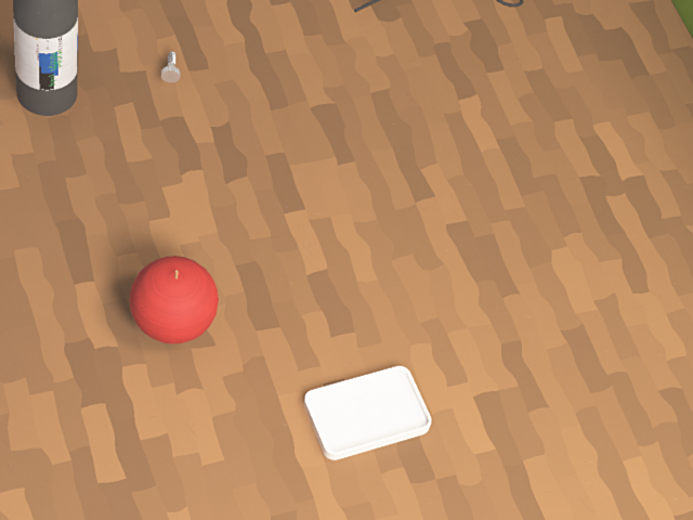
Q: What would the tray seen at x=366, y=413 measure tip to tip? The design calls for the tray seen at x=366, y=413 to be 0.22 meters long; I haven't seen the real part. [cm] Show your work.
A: Distance ≈ 155.1 cm
Opposite edges: (313, 428), (421, 396)
Span in pixels = √((421 − 313)² + (428 − 396)²) = 113 px
Focal length ≈ 1720 px
True span = distance × span in pixels / focal length = 155.1 × 113 / 1720 = 10.2 cm
